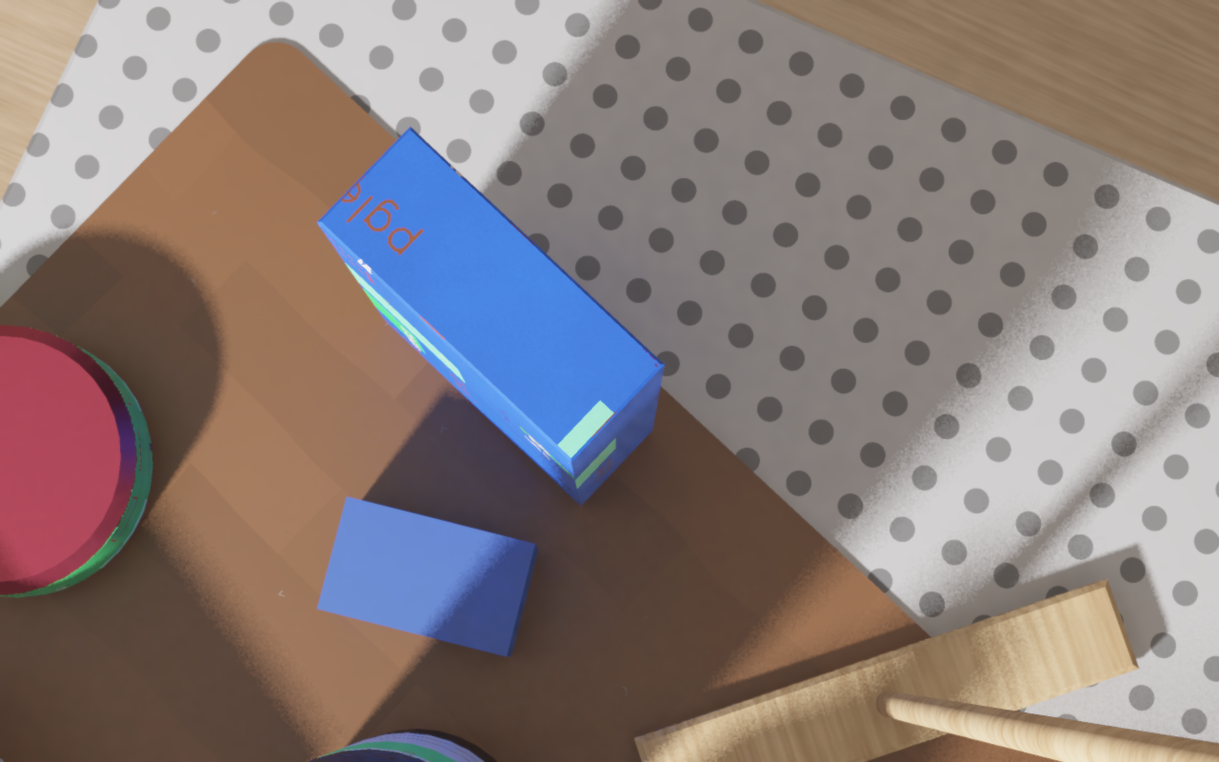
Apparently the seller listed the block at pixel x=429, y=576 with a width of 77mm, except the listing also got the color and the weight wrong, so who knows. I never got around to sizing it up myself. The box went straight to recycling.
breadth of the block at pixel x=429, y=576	36mm
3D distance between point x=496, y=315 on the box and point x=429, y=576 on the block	158mm
